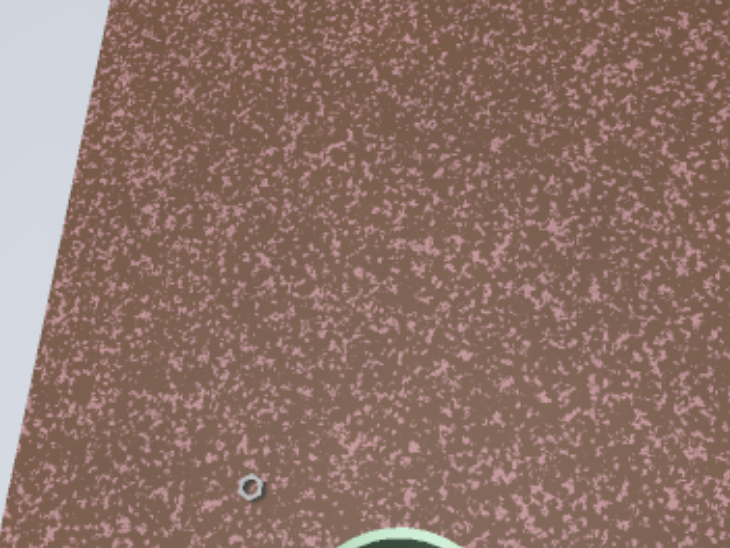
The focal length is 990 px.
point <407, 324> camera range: 17 inches
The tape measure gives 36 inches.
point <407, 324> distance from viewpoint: 36 inches
